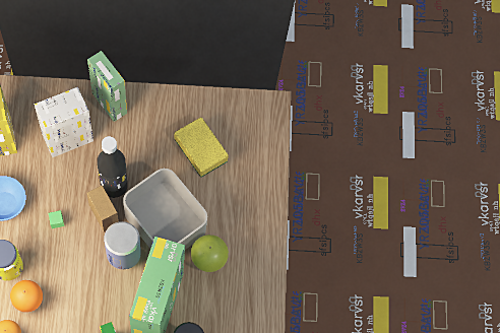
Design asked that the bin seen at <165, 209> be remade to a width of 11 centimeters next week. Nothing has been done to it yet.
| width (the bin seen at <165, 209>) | 14 centimeters |
